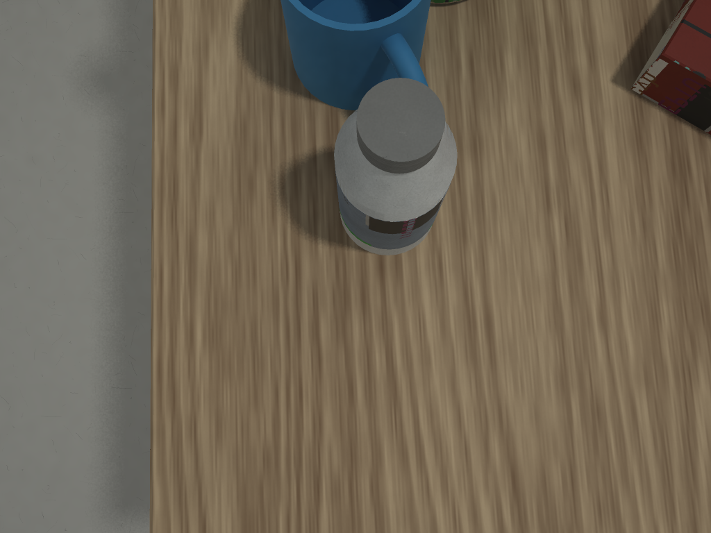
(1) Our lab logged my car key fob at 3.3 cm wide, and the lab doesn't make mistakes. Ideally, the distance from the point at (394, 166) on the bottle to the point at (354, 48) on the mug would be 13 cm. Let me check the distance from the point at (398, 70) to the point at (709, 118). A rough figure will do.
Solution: 17 cm
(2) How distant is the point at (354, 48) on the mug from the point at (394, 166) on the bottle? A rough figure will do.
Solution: 8 cm
